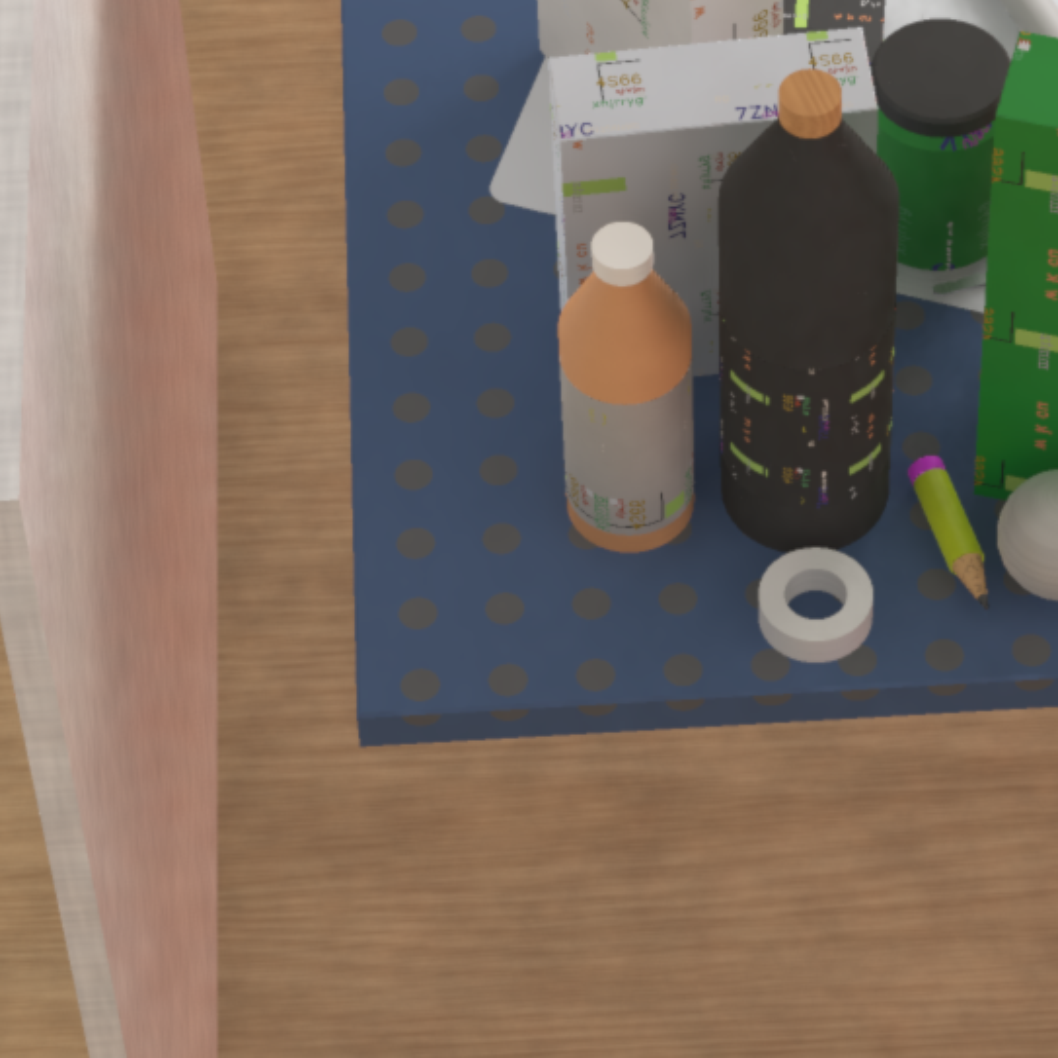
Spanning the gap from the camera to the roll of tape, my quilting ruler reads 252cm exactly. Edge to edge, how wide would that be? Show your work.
Depth ≈ 252.0 cm, as given
Endpoints: (758, 604), (871, 604)
Size in pixels = 871 - 758 = 113 px
Focal length ≈ 4970 px
Physical size = depth · size in pixels / focal length = 252.0 · 113 / 4970 = 5.7 cm
